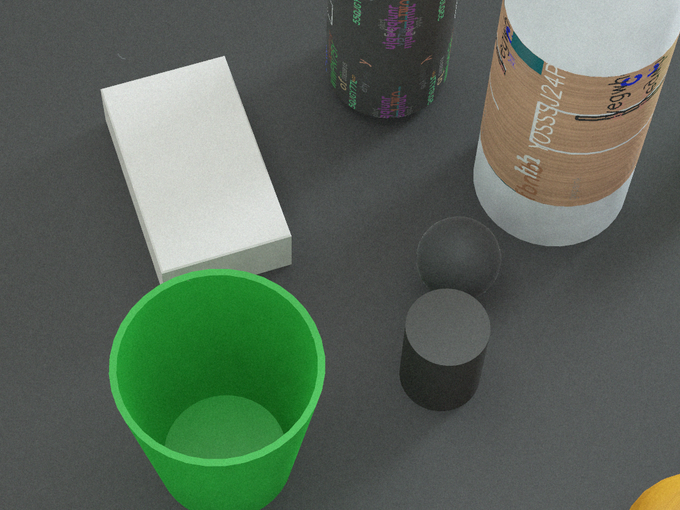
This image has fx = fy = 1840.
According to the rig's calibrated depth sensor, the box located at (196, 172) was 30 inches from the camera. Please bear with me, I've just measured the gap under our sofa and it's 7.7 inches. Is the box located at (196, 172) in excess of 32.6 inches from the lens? no
